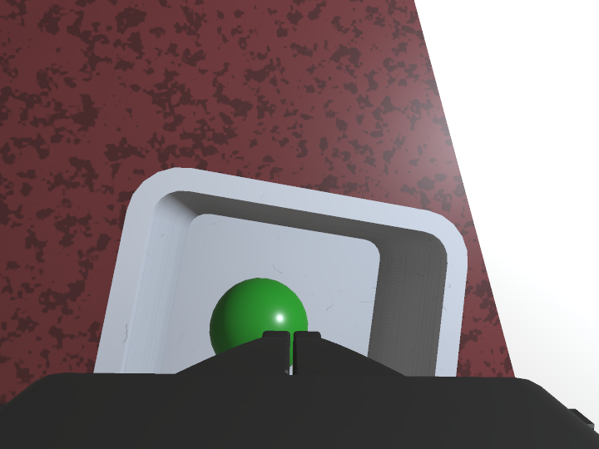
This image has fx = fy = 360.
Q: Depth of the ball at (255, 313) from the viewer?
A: About 132 millimetres
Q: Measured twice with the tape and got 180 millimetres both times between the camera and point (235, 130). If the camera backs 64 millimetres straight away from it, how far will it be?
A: 244 millimetres
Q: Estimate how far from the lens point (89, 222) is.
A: About 168 millimetres
